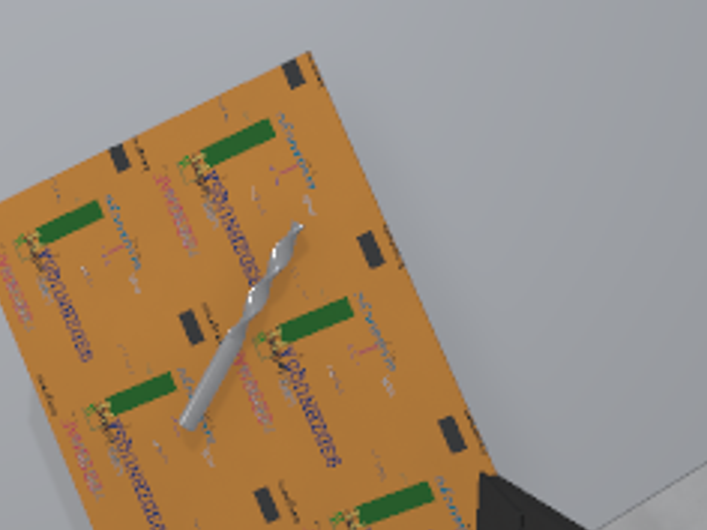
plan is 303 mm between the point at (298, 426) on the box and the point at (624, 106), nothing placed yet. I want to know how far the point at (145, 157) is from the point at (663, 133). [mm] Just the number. 274
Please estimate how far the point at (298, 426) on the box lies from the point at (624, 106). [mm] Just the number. 249
